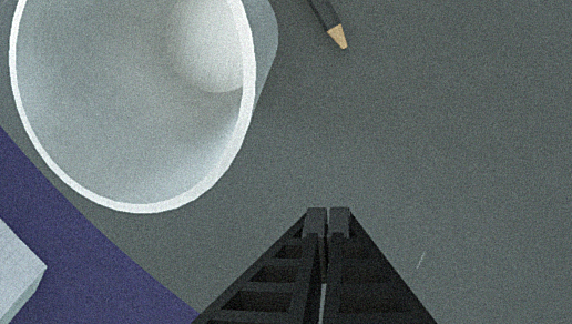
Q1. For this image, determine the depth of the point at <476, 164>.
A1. 183 mm

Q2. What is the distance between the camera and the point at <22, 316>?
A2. 1560 mm

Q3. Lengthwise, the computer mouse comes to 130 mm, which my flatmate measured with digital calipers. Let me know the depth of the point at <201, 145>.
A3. 138 mm

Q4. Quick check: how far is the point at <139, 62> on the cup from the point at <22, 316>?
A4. 2027 mm

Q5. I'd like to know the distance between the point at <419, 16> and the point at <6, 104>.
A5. 255 mm

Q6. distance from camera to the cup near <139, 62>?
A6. 165 mm

